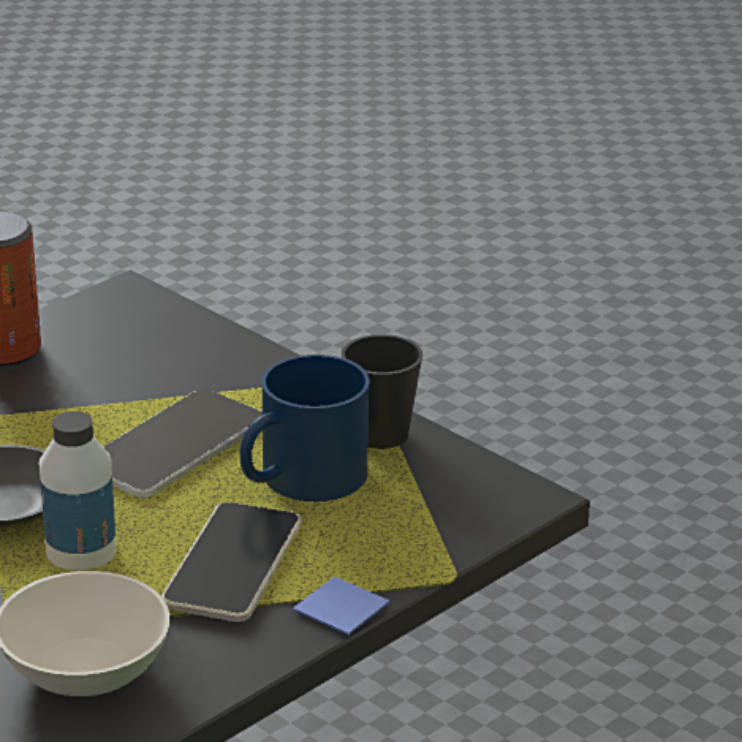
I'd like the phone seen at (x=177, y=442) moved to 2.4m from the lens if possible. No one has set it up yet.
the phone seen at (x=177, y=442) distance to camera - 1.87m.
